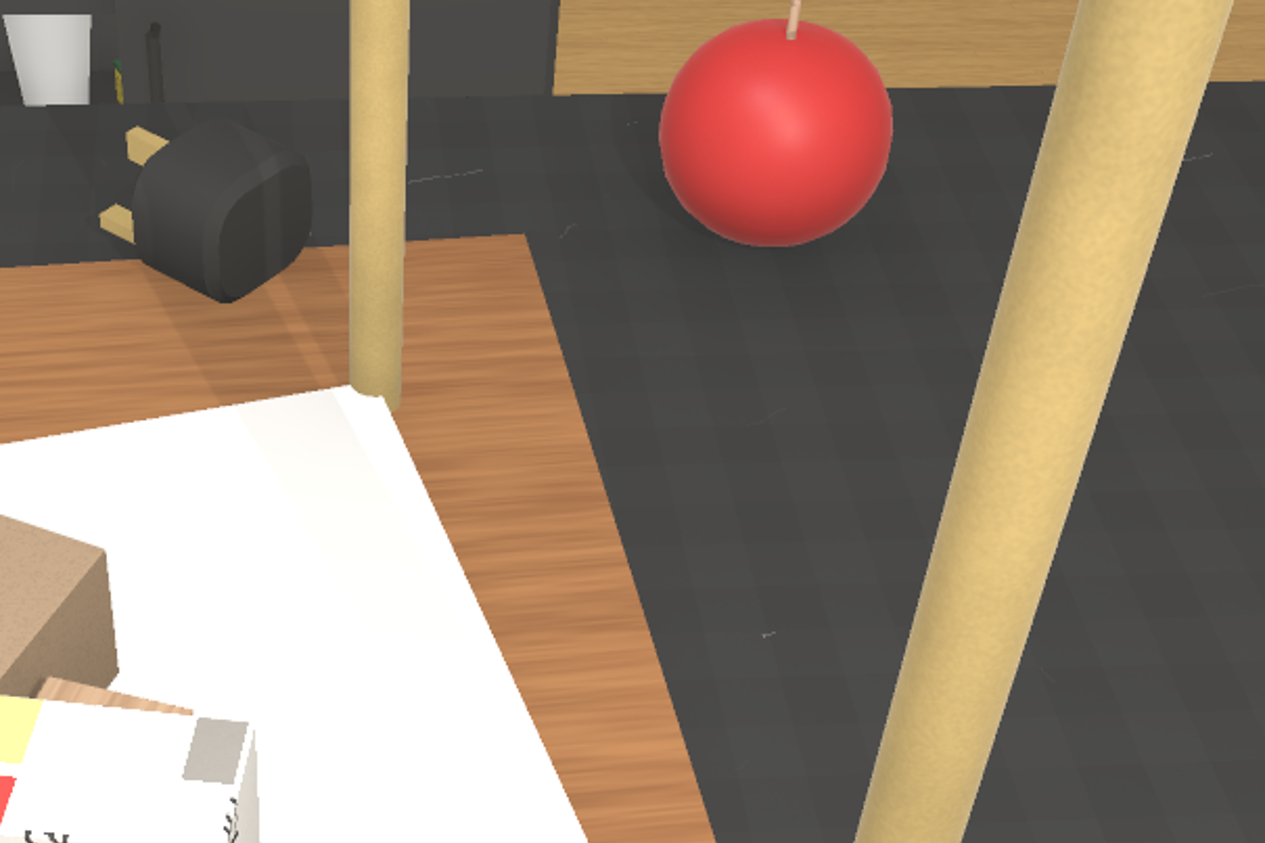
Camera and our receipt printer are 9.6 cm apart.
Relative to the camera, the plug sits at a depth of 51.6 cm.
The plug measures 4.7 cm across.
